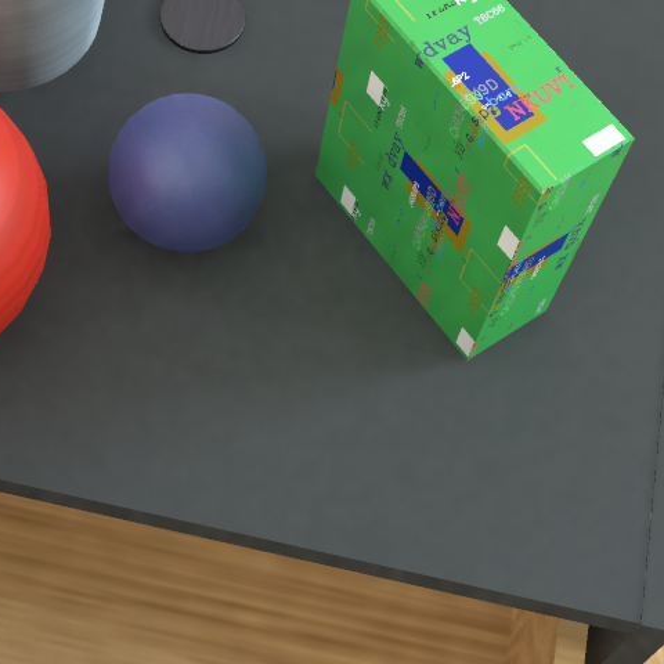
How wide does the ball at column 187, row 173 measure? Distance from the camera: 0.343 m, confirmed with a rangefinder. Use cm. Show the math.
Depth ~ 34.3 cm, as given
Edges: (131, 117), (243, 228)
Size in pixels = sqrt((243 - 131)**2 + (228 - 117)**2) = 158 px
Focal length ~ 1580 px
Real size = depth * size in pixels / focal length = 34.3 * 158 / 1580 = 3.4 cm
